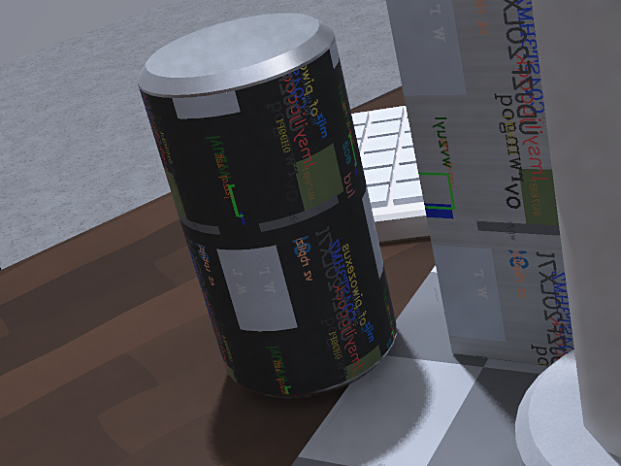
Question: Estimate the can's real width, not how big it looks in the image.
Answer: 64 millimetres

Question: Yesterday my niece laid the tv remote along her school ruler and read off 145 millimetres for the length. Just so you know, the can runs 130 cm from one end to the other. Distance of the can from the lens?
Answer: 328 millimetres

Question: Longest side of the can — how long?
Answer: 130 cm can't be right. It looks like about 132 millimetres.

